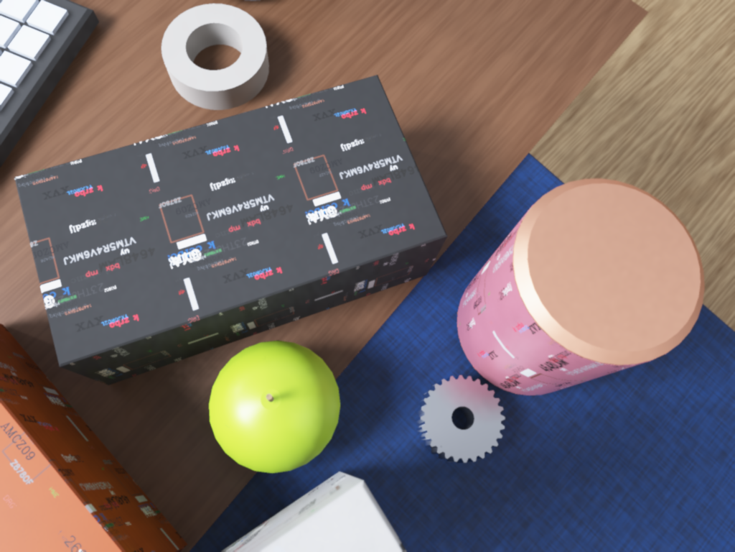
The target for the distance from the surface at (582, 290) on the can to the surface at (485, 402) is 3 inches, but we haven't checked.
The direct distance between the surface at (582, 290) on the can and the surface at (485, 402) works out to 4 inches.
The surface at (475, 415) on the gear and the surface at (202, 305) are 6 inches apart.
